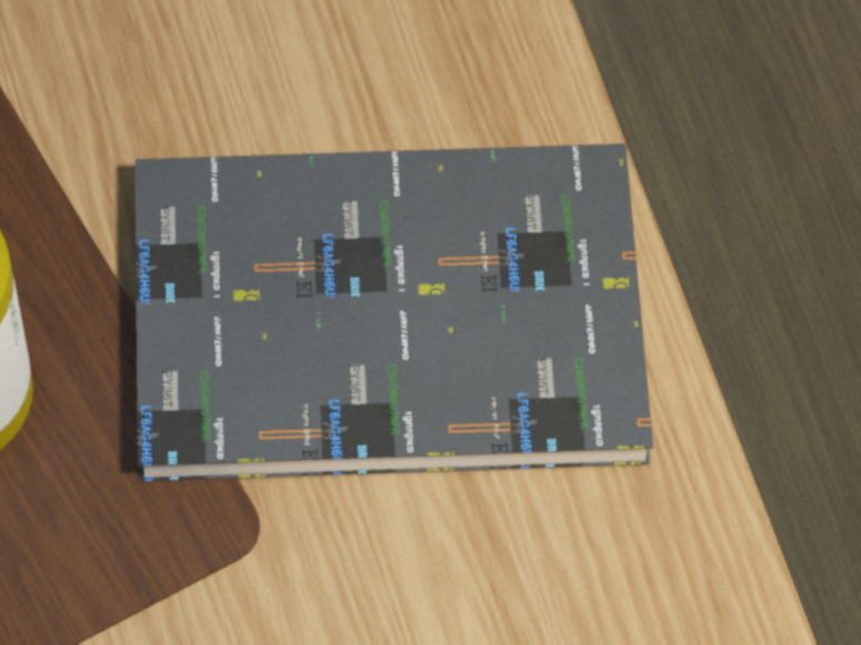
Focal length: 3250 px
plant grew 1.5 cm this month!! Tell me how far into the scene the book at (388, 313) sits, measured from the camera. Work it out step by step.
Physical span ≈ 19.9 cm
Edges: (136, 320), (640, 303)
Span in pixels = √((640 − 136)² + (320 − 303)²) = 504 px
Distance = focal length × physical span ÷ span in pixels = 3250 × 19.9 ÷ 504 = 128.3 cm
